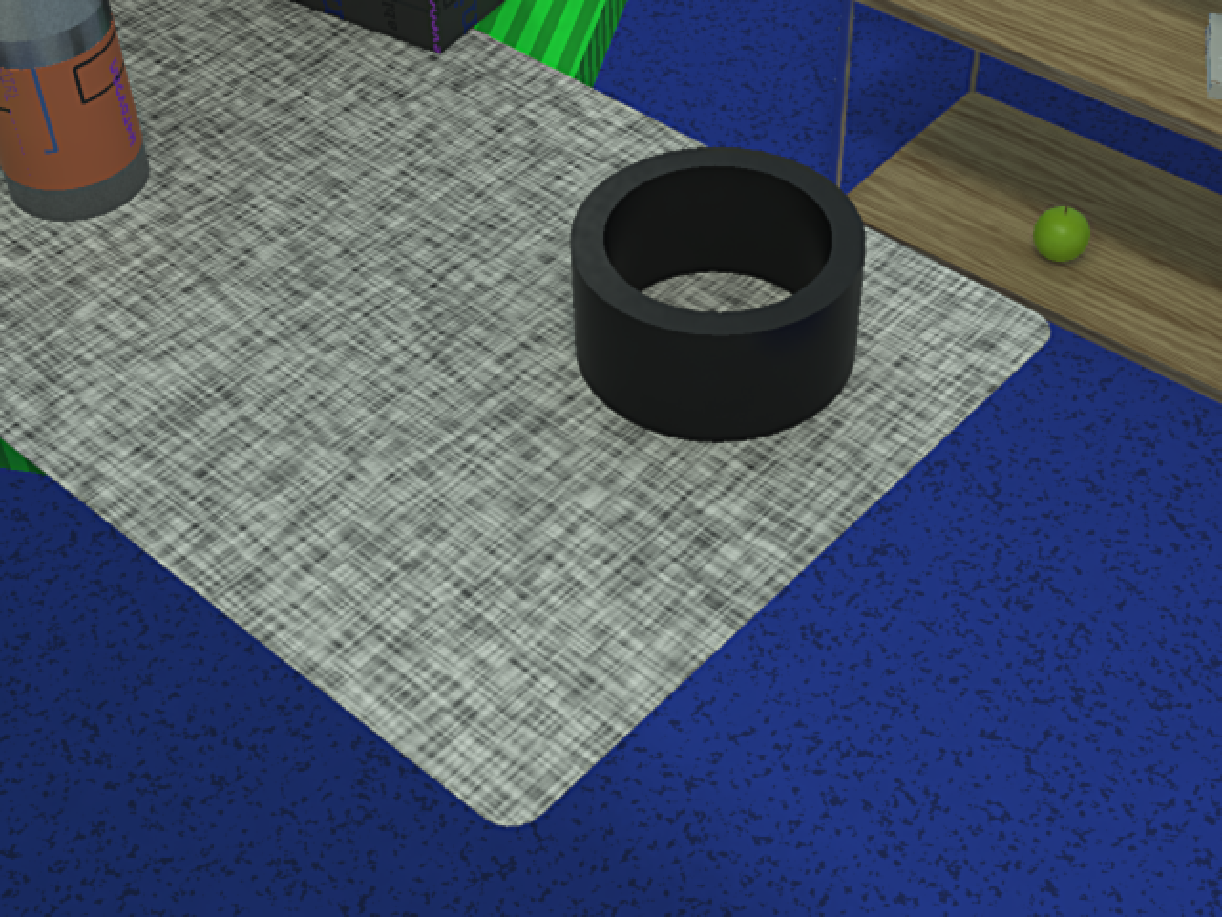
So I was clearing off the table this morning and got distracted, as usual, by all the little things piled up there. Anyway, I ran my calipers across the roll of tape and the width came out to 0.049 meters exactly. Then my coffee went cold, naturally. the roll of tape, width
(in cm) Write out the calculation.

Actual size = 4.9 cm, as given
There's nothing to calculate: the width is 4.9 cm.
